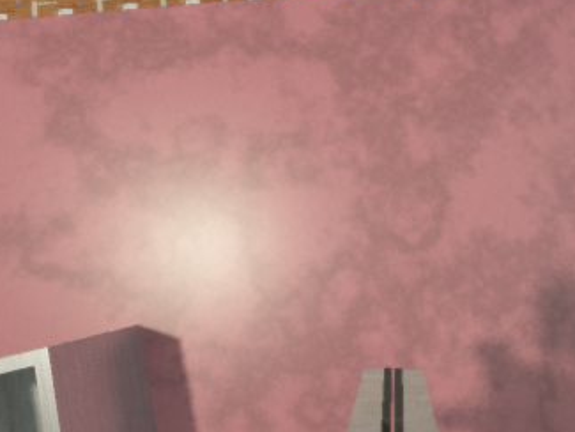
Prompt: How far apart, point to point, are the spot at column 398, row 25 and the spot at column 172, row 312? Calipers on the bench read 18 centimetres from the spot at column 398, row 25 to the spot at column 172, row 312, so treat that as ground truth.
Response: 18 centimetres.

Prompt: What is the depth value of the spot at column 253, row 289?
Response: Around 23.5 centimetres.

